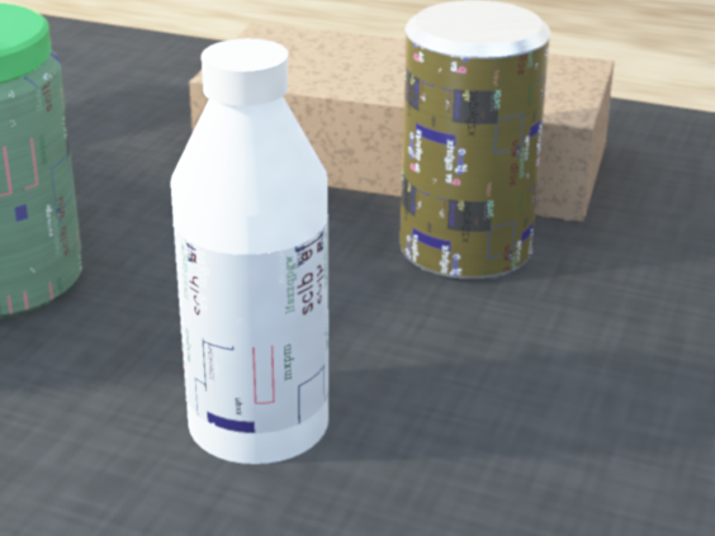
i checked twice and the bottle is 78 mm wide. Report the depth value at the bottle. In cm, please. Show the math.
Real span = 7.8 cm (from the question)
Edge pixels: (176, 252), (327, 250)
Span in the image = sqrt((327 - 176)**2 + (252 - 250)**2) = 151 px
Focal length ~ 1290 px
Distance = focal length * real span / span in the image = 1290 * 7.8 / 151 = 66.6 cm
